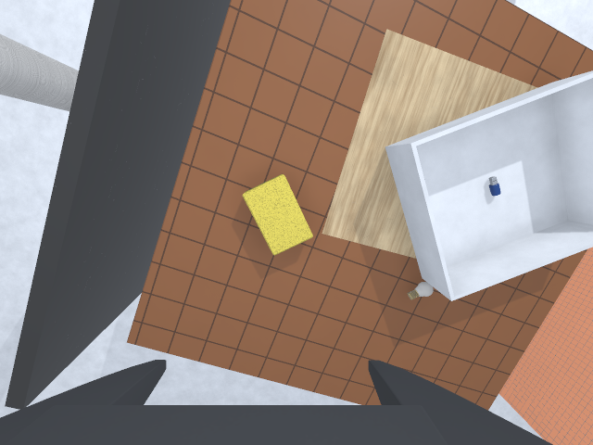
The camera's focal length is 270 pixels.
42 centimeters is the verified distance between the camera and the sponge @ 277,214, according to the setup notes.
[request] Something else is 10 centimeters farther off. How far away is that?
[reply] 52 centimeters
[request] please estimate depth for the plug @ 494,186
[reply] Roughly 46.2 centimeters
